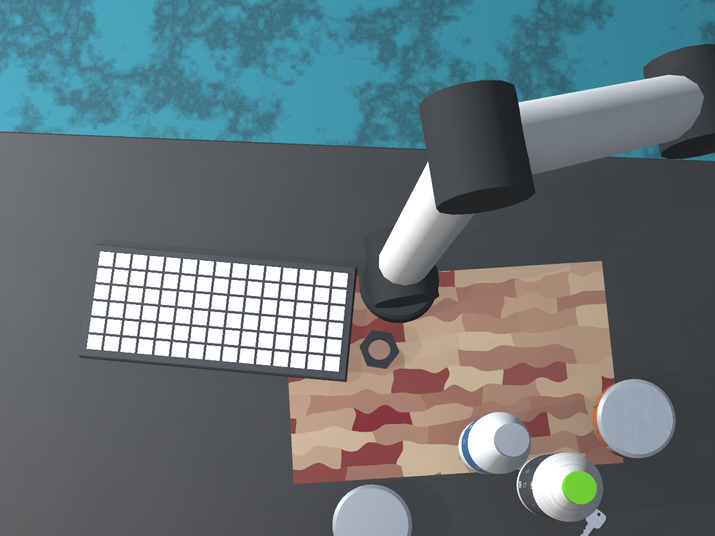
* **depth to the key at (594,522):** 118.1 cm
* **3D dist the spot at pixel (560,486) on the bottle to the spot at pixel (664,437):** 19.9 cm
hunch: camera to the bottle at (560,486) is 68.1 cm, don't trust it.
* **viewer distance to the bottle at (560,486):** 102.5 cm
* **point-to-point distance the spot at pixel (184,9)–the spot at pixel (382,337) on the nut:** 122.4 cm
